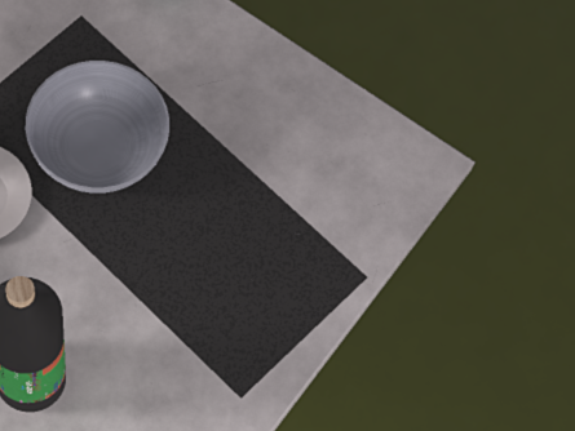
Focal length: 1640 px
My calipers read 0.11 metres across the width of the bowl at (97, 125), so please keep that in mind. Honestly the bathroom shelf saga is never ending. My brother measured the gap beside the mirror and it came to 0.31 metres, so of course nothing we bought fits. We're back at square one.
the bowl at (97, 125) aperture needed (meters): 0.11
